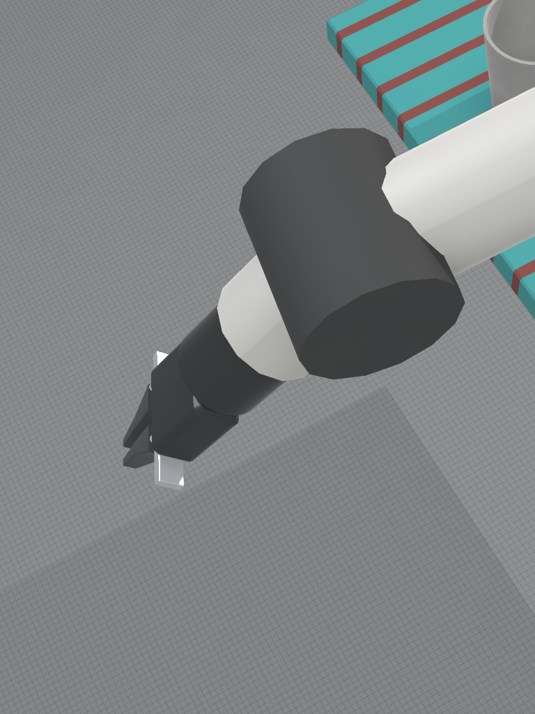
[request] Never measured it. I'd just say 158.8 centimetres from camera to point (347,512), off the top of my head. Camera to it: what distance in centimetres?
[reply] 186.9
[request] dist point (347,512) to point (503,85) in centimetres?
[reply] 91.3
